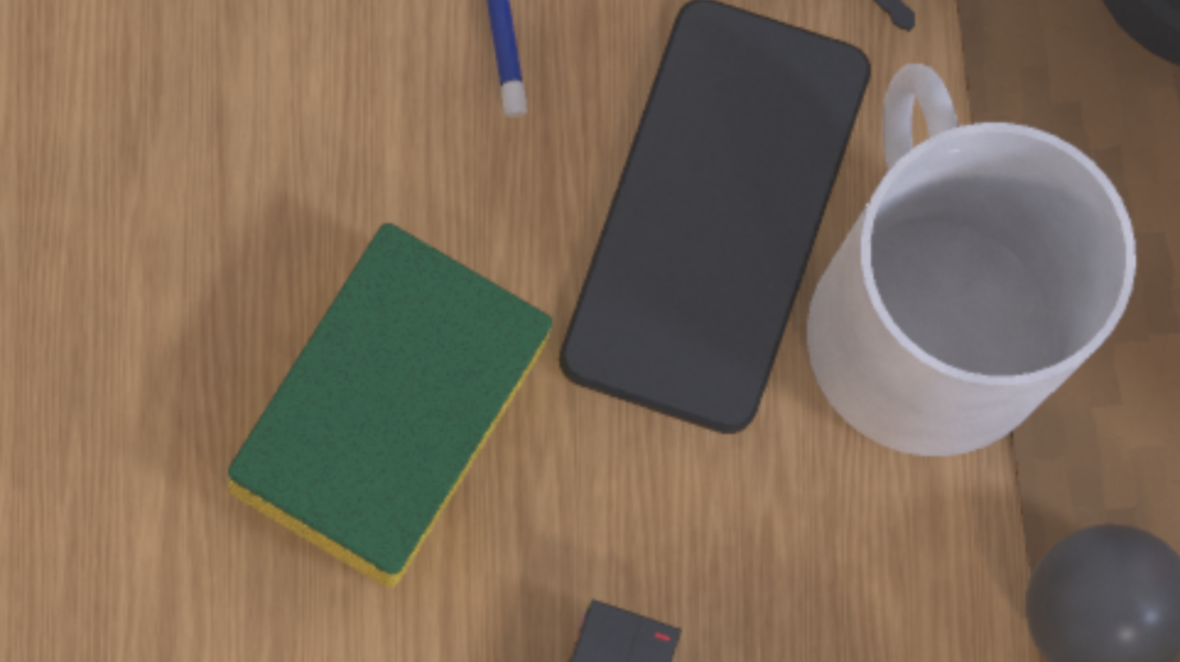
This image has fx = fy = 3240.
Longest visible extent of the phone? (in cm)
15 cm
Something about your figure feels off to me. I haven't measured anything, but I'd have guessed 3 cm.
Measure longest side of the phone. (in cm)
15 cm
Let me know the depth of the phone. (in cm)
116 cm
